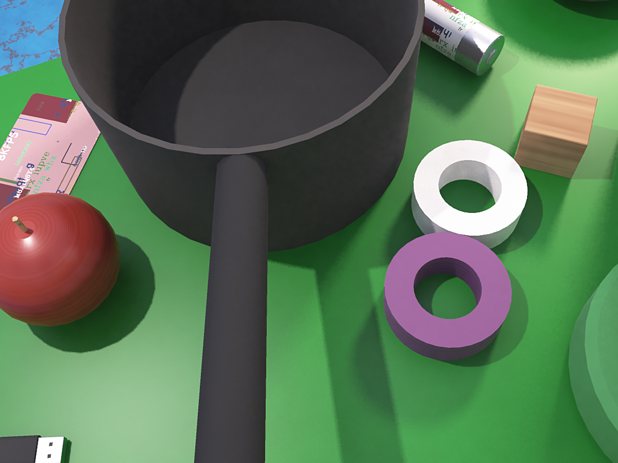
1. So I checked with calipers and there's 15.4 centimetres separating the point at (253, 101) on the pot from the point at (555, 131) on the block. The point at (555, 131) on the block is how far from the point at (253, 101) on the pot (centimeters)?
15.4 centimetres
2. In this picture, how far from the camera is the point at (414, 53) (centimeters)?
27.9 centimetres
